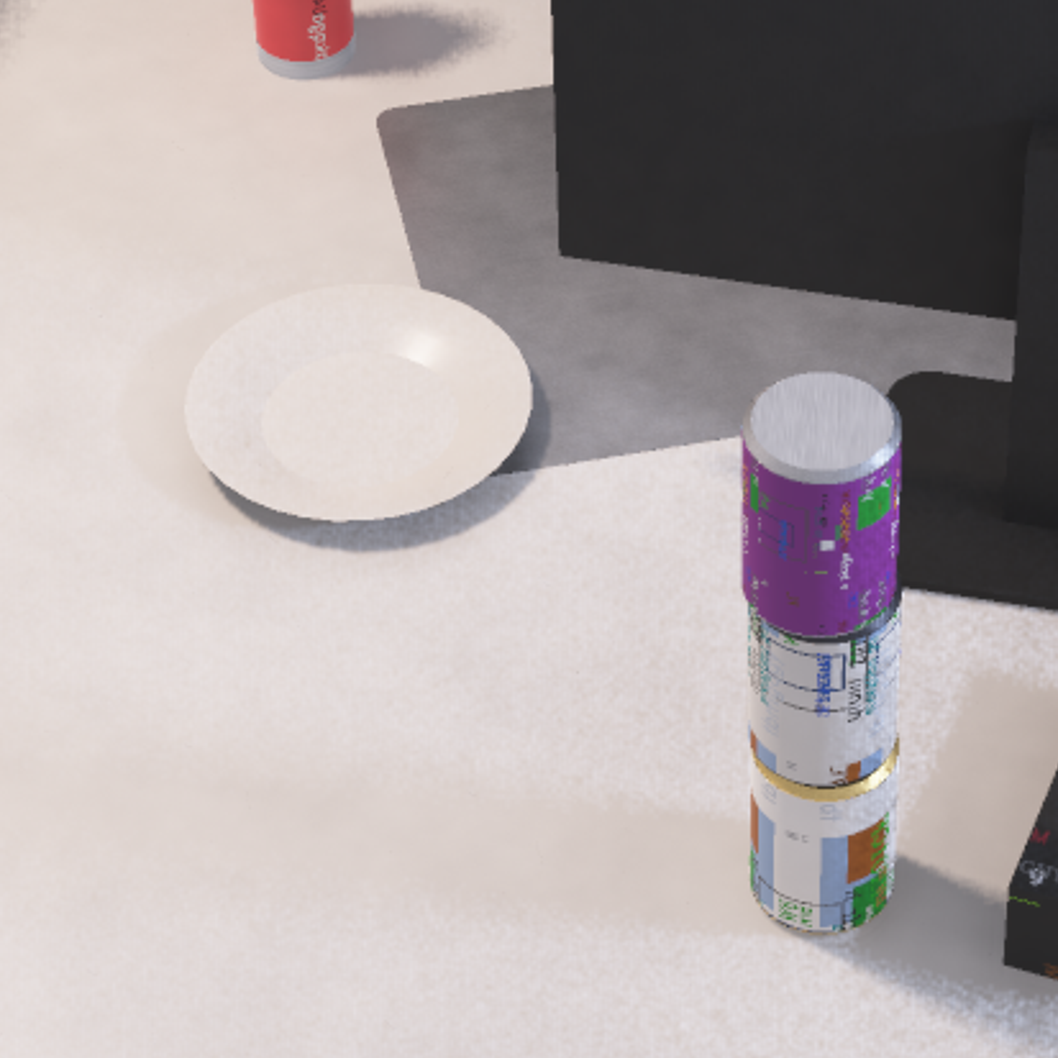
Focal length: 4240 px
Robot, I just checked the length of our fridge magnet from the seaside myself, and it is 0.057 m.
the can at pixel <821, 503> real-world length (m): 0.13
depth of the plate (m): 2.44
